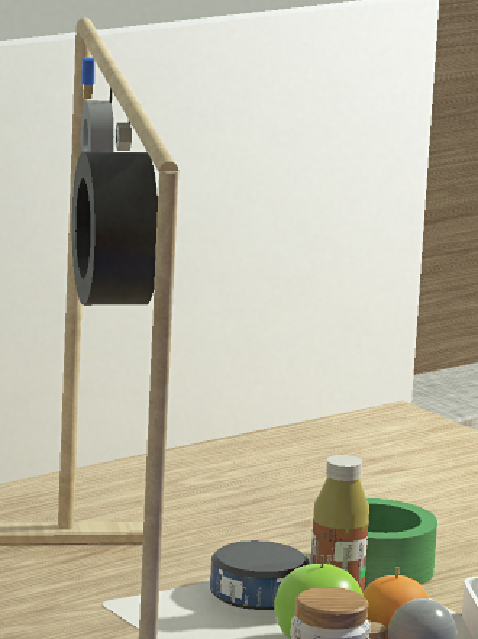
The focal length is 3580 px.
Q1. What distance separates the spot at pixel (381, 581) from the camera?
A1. 9.8 feet

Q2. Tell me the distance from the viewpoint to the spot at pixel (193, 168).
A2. 11.1 feet

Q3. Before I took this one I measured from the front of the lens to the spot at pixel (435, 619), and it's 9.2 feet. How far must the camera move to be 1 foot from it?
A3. 8.2 feet

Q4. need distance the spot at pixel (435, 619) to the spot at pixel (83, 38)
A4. 1.8 feet

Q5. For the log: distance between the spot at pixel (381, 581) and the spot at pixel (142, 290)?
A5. 1.4 feet

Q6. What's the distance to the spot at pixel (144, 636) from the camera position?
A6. 8.5 feet

